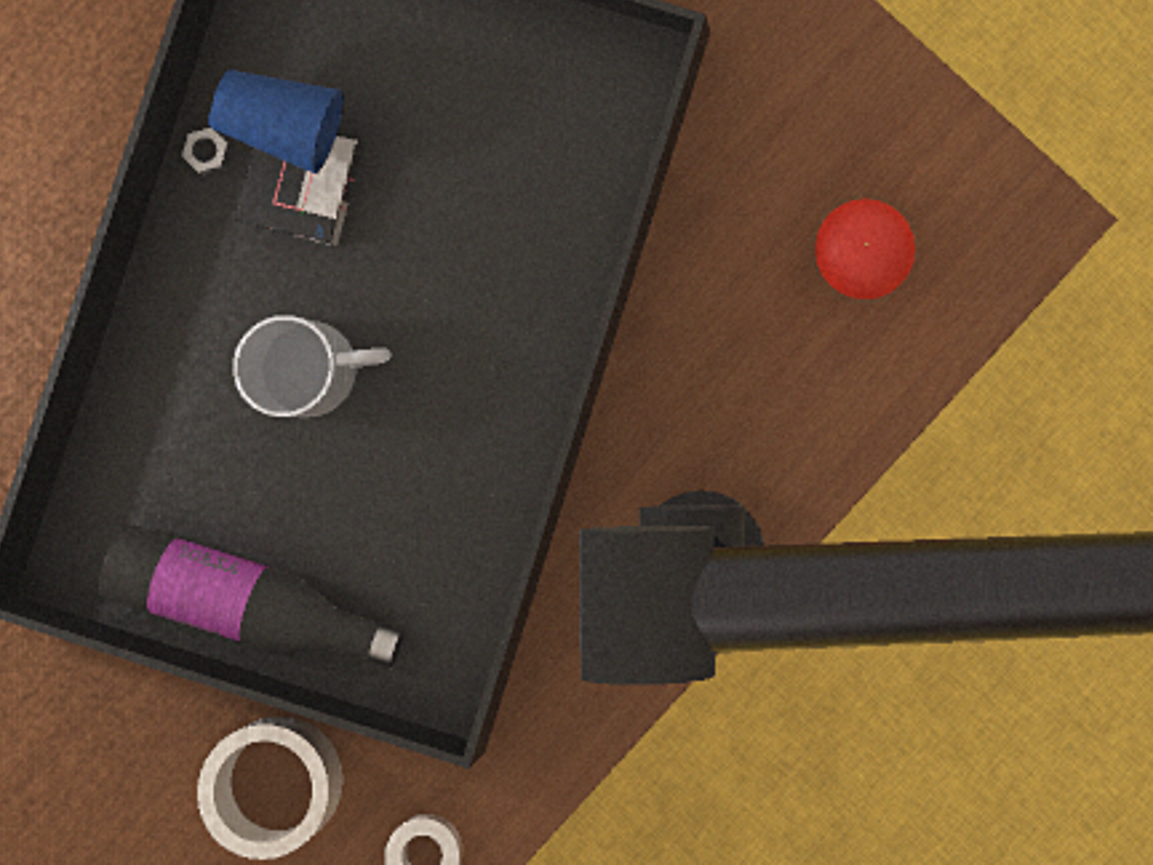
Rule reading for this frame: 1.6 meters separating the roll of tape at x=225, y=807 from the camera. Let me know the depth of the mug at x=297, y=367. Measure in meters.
1.7 meters
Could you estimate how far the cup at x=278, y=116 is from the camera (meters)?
1.6 meters
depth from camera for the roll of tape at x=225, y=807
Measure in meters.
1.6 meters
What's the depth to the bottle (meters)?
1.6 meters
